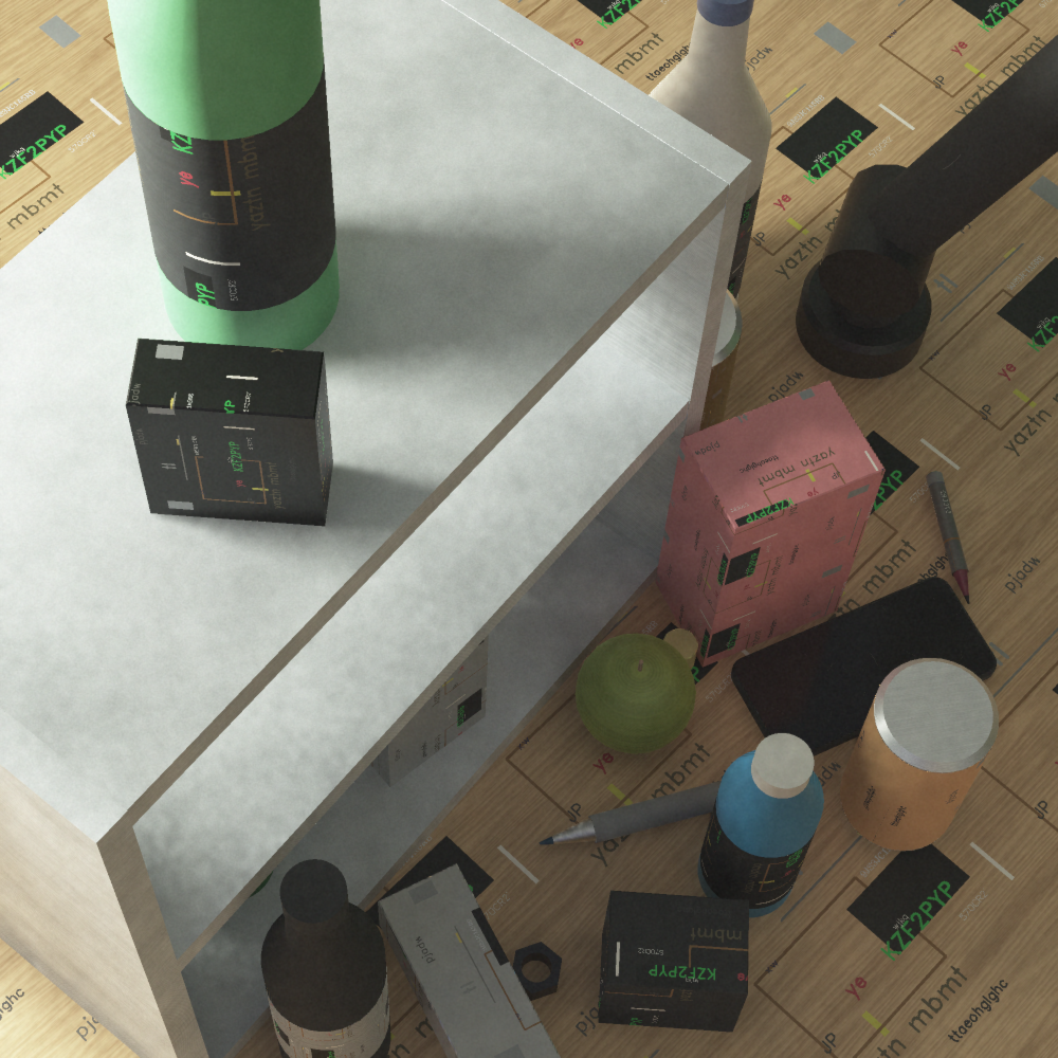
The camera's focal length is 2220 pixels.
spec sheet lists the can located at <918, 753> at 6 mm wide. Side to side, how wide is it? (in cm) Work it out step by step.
6 mm can't be right, so I'll go by the picture.
Depth ≈ 117.6 cm
Edge pixels: (862, 727), (972, 781)
Apparent size = √((972 - 862)² + (781 - 727)²) = 123 px
Actual size = depth · apparent size / focal length = 117.6 · 123 / 2220 = 6.5 cm
